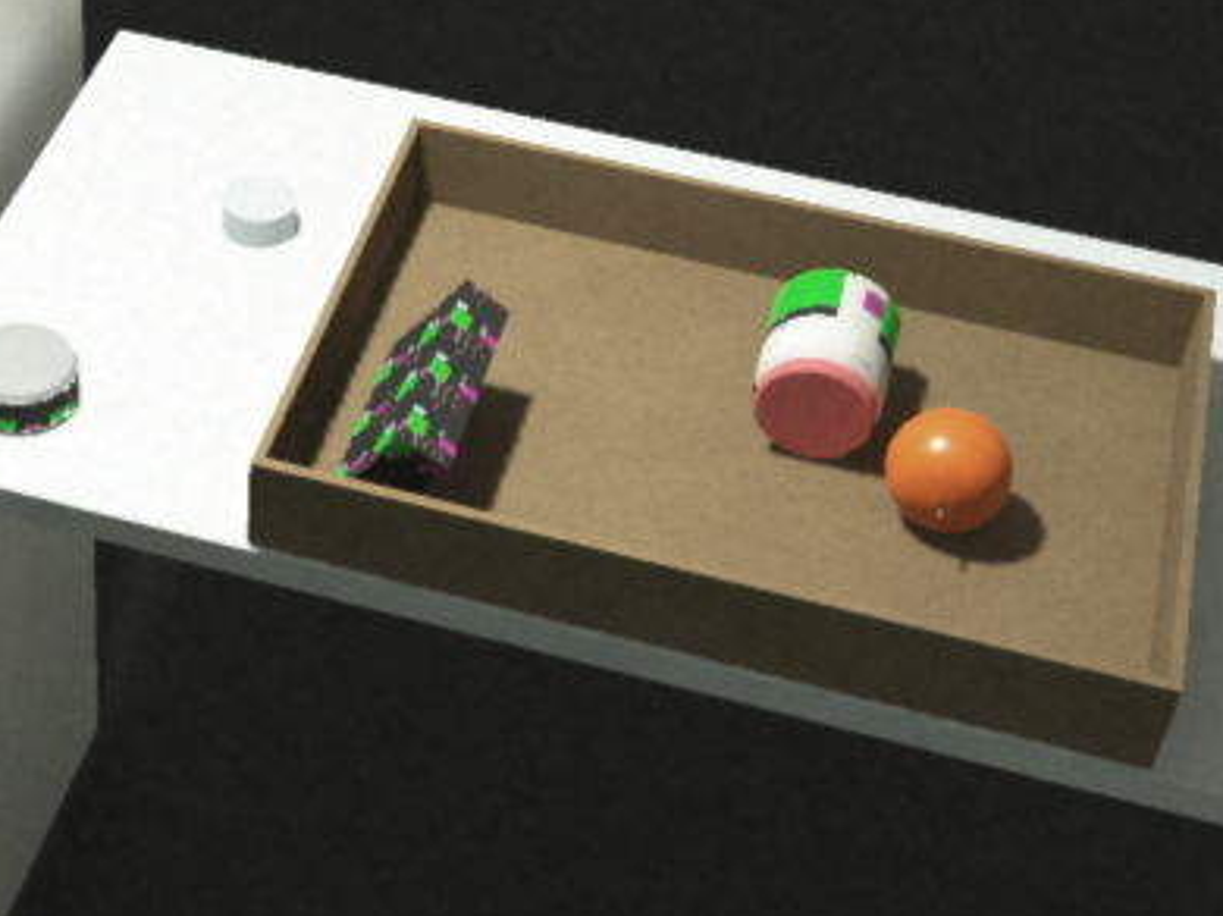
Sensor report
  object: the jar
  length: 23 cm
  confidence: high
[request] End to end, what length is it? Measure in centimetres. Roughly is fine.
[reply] 23 cm
